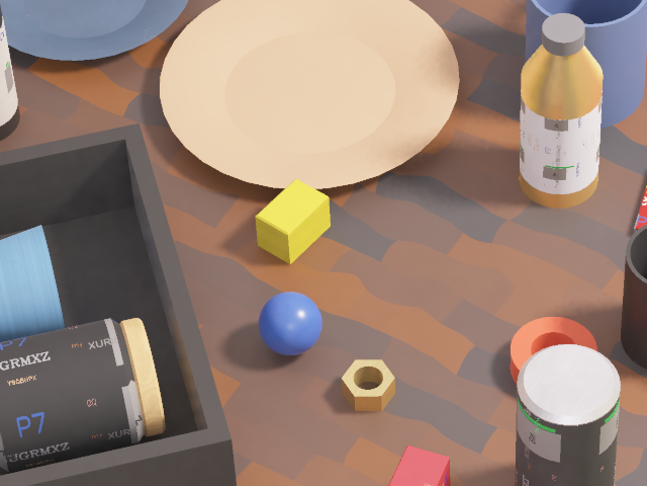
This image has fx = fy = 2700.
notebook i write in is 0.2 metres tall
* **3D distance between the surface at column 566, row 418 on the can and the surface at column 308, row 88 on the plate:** 0.47 metres
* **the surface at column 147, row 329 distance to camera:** 1.92 metres
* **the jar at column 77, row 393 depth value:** 1.79 metres
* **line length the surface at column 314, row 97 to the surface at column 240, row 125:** 0.06 metres
